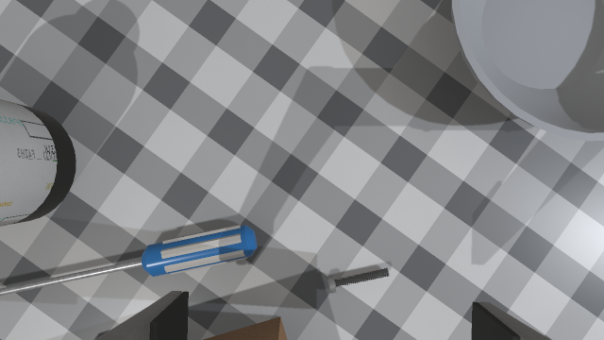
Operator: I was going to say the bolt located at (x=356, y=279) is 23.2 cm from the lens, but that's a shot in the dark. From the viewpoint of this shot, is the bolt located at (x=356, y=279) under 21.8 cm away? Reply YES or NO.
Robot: YES.
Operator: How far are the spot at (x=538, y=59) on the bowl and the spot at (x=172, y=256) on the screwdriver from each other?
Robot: 18.4 cm.
